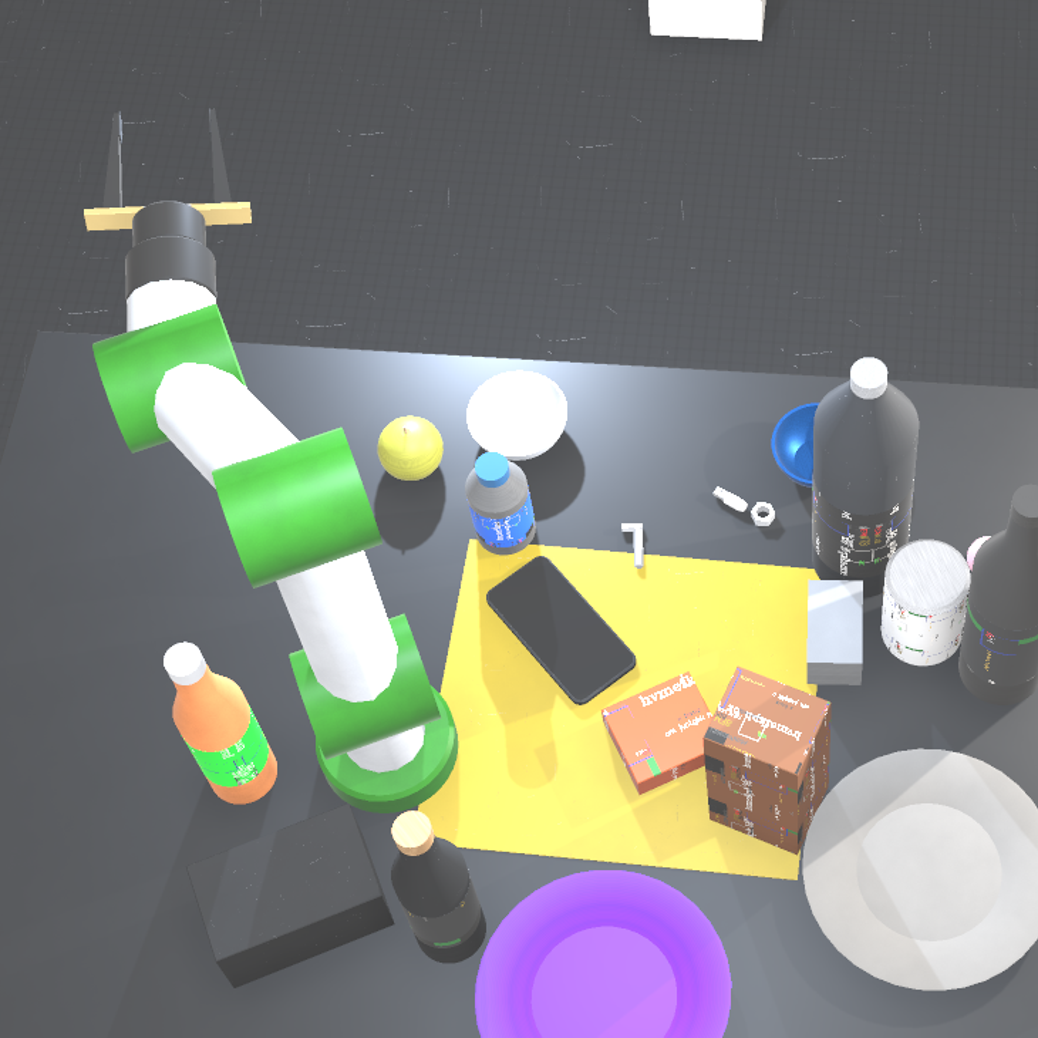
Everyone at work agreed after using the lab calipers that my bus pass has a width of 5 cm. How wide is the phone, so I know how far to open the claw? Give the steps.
Depth ≈ 205.0 cm
Edge pixels: (531, 655), (589, 604)
Size in pixels = √((589 − 531)² + (655 − 604)²) = 77 px
Focal length ≈ 2260 px
Physical size = depth × size in pixels ÷ focal length = 205.0 × 77 ÷ 2260 = 7.0 cm
